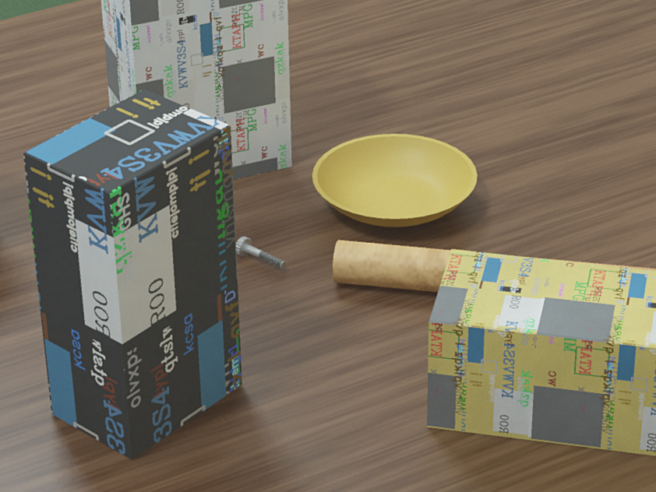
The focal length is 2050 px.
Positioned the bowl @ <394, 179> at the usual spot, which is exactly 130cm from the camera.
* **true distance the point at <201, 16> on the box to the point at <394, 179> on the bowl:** 16.5cm
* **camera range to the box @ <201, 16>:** 123.9cm
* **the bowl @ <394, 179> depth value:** 130cm
